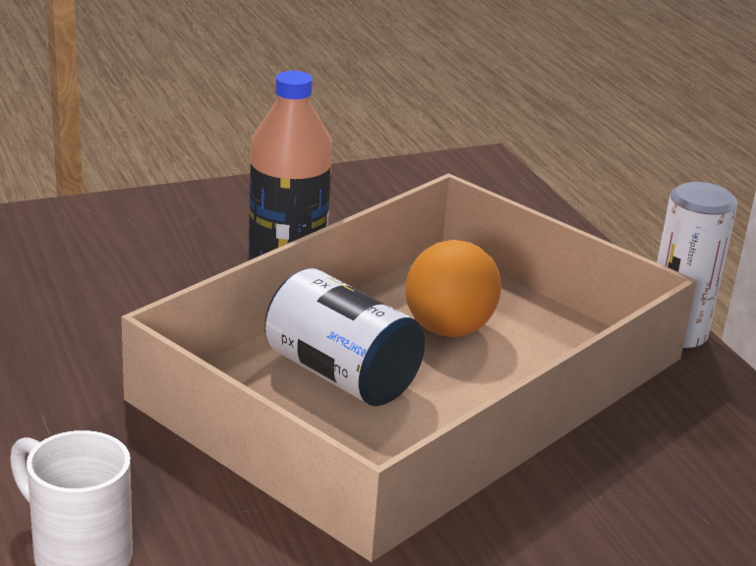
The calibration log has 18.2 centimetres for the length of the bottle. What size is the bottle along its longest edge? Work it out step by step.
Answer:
Physical span ≈ 18.2 cm (your figure)
So the length is 18.2 cm.
